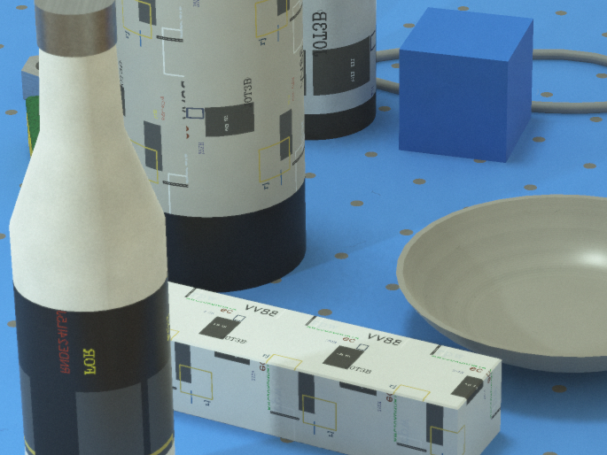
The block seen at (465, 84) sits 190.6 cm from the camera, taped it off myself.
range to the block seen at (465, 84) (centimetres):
190.6
